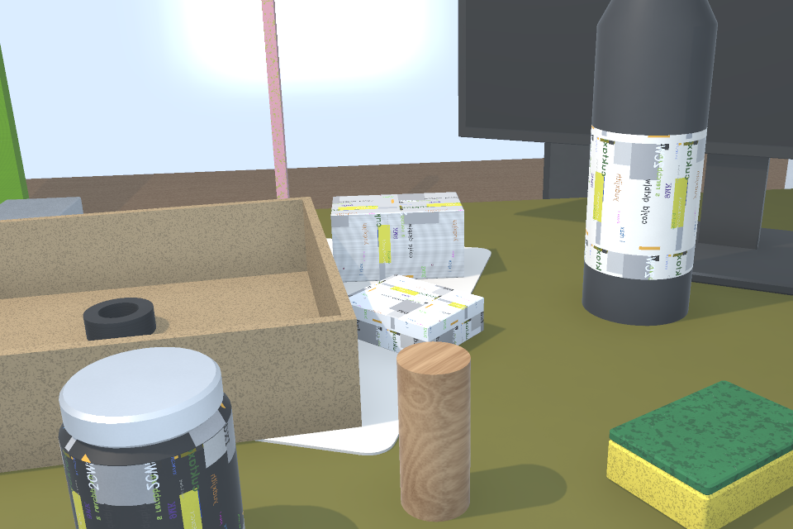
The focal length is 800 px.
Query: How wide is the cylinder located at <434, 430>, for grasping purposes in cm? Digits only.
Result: 3.6
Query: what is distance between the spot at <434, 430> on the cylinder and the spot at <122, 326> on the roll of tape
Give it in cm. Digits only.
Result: 32.4
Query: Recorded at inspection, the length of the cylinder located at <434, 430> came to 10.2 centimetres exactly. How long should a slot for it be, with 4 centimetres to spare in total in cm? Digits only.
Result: 14.2
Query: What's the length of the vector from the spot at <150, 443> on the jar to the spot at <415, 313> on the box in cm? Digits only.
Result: 32.4
